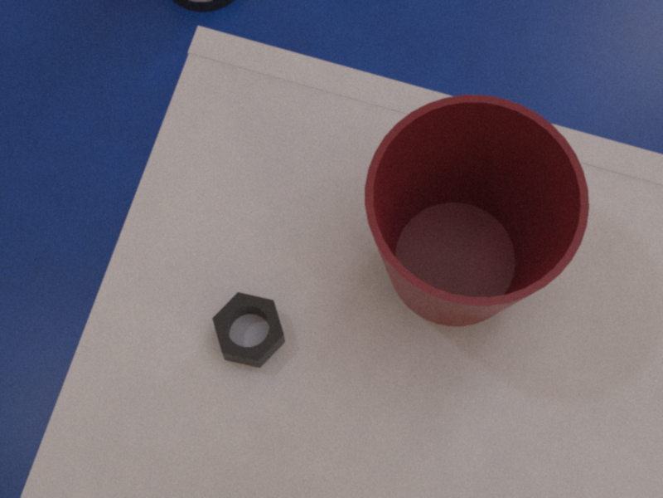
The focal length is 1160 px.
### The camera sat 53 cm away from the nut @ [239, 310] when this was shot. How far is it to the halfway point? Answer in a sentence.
It works out to 26.5 cm.

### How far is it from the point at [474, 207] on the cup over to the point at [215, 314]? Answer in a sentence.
It comes to 13.2 cm.

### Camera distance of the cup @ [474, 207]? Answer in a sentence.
It's 55.2 cm away.

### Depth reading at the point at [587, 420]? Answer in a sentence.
It's 52.6 cm away.

